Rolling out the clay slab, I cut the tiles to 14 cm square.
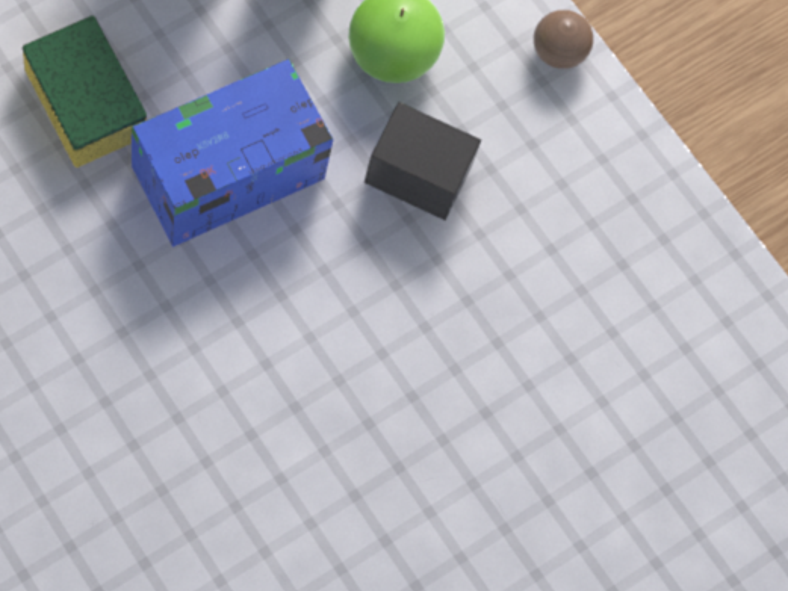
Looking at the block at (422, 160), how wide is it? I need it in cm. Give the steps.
Distance from the camera: about 151.1 cm
Opposite edges: (379, 141), (465, 181)
Size in pixels = sqrt((465 - 379)^2 + (181 - 141)^2) = 95 px
Focal length: about 2210 px
Real size = distance from the camera * size in pixels / focal length = 151.1 * 95 / 2210 = 6.5 cm
